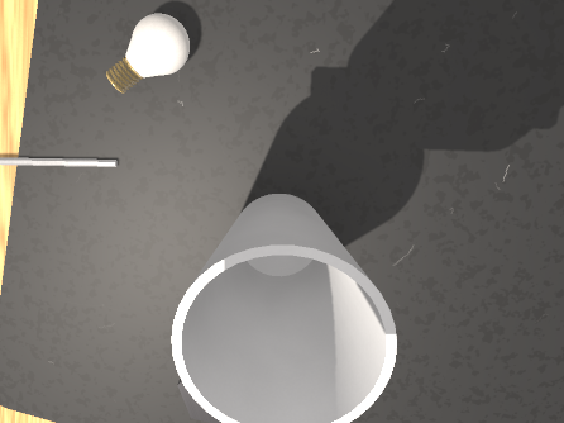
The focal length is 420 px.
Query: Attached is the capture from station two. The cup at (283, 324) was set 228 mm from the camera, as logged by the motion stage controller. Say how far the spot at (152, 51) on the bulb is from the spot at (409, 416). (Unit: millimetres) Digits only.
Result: 296
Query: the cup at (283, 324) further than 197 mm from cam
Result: yes
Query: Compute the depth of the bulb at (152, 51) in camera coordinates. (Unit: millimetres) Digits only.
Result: 209
